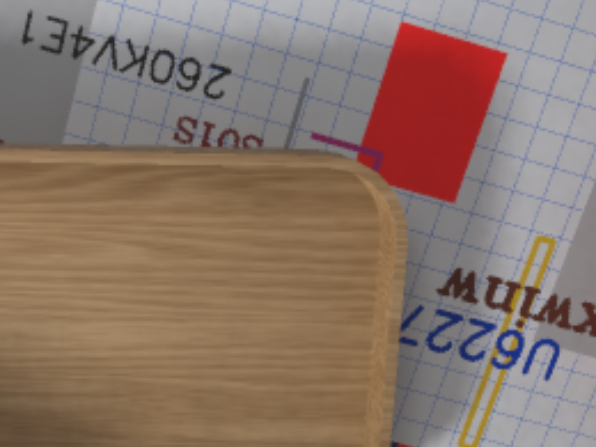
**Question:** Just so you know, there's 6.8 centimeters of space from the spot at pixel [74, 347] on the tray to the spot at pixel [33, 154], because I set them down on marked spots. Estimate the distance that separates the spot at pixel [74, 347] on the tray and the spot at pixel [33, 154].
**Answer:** 6.8 centimeters

